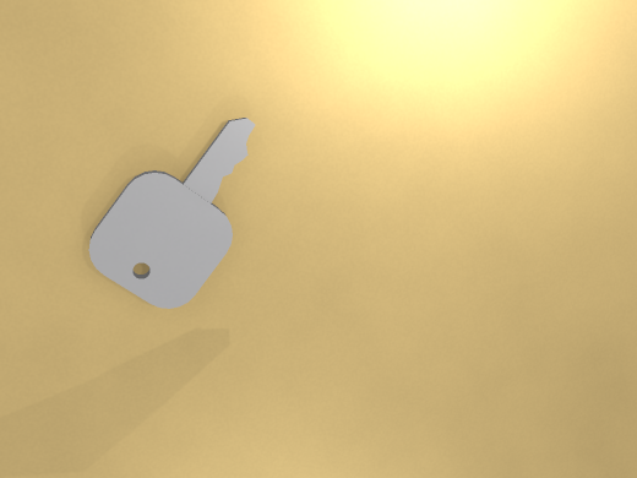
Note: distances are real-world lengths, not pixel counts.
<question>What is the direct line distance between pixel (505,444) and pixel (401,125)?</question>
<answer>approx. 10.1 centimetres</answer>
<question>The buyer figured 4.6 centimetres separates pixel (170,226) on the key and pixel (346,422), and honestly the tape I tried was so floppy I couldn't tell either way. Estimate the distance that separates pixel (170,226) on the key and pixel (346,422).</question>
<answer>approx. 7.3 centimetres</answer>
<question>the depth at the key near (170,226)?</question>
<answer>approx. 16.9 centimetres</answer>
